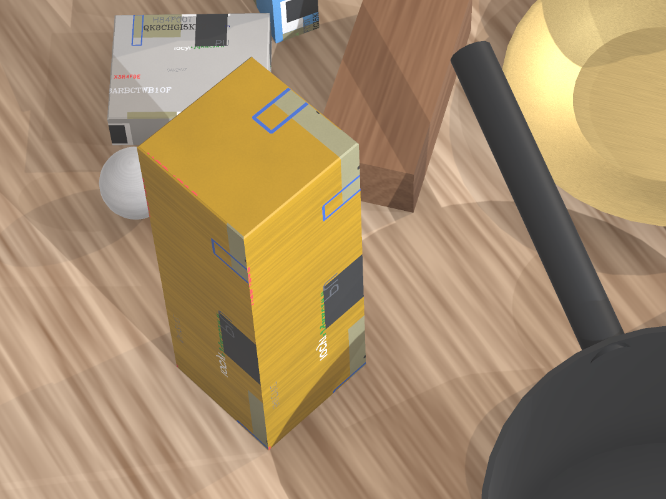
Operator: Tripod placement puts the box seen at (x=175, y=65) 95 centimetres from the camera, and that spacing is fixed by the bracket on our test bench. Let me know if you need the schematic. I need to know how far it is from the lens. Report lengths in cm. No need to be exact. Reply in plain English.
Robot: It's 95 centimetres away.
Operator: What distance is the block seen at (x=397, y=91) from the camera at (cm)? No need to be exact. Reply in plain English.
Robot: Depth: 93 centimetres.
